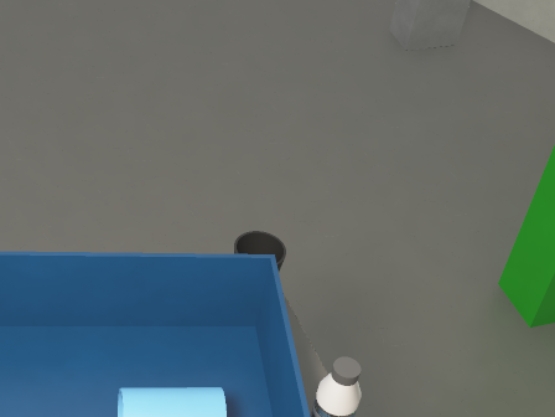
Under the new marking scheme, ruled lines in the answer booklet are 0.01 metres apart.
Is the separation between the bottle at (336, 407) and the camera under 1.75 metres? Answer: Yes
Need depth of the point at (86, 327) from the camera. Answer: 1.42 metres
